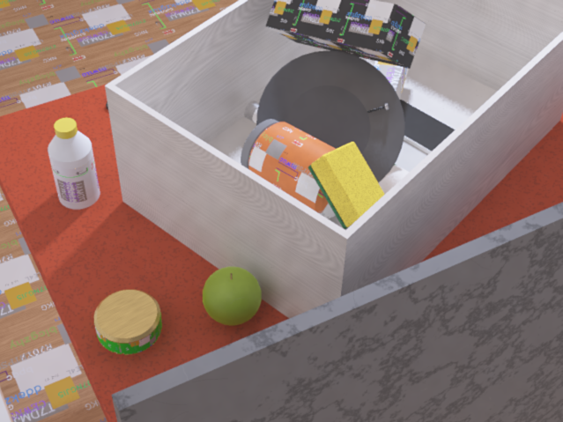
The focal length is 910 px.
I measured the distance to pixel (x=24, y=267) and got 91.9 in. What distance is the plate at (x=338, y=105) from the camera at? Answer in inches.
56.2 in
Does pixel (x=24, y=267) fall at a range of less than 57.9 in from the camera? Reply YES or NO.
NO
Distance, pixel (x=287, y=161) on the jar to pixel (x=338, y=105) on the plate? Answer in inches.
8.2 in
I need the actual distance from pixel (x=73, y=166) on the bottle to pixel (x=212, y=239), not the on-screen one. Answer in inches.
9.7 in
